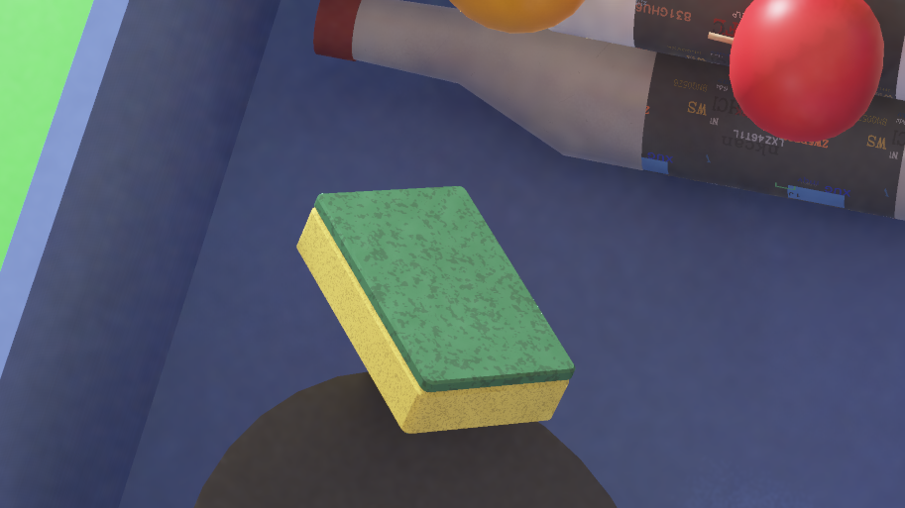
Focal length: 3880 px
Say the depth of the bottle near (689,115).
1.63 m
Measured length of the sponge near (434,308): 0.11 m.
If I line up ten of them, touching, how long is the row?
1.1 m
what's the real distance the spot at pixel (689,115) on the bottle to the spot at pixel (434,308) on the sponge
0.23 m
